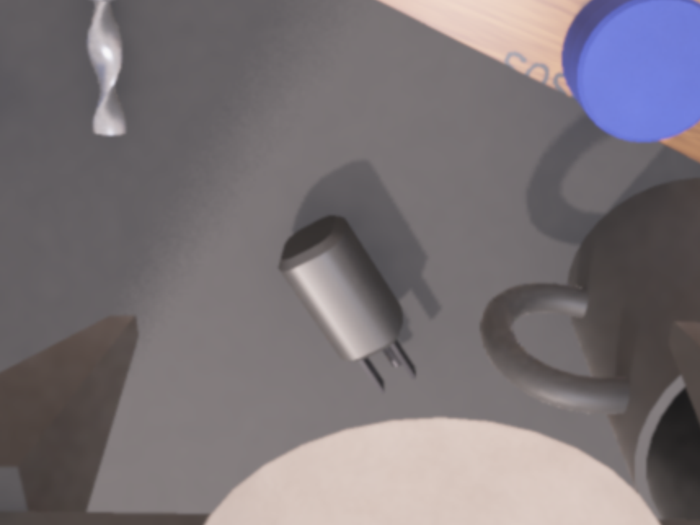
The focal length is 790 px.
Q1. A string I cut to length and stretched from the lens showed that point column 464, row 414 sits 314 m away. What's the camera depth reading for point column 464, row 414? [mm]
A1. About 314mm, going by the photo. Is 314 m a typo?

